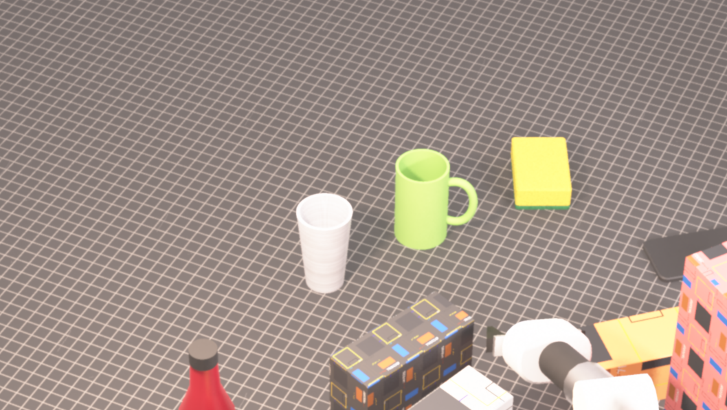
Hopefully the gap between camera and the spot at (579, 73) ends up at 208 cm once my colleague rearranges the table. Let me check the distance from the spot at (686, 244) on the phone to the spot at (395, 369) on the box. 59 cm.
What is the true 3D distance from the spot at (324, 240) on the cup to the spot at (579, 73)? 58 cm.
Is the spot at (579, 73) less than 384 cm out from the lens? Yes.
